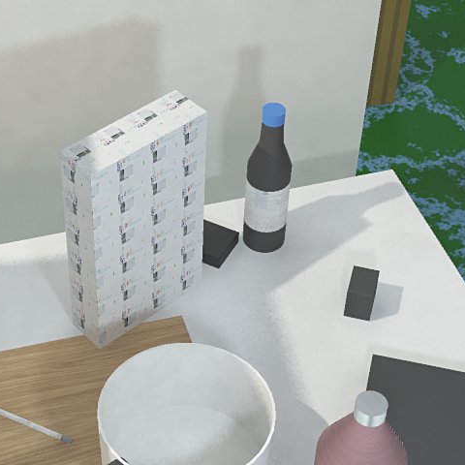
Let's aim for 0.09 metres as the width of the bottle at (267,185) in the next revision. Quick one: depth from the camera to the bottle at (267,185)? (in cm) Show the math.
Actual size ≈ 5.8 cm
Edge pixels: (246, 176), (290, 179)
Size in the image = √((290 − 246)² + (179 − 176)²) = 44 px
Focal length ≈ 1200 px
Depth = focal length × actual size ÷ size in the image = 1200 × 5.8 ÷ 44 = 158.2 cm
